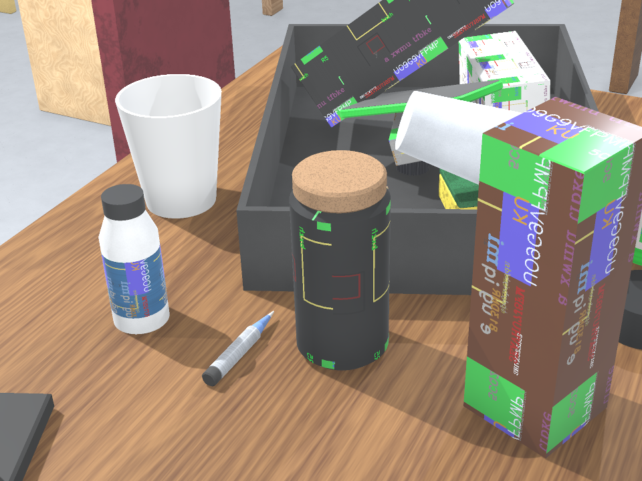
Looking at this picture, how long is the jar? 15.4cm
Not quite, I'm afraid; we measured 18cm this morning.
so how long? 18cm
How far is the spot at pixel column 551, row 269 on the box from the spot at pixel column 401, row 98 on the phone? 44.1cm
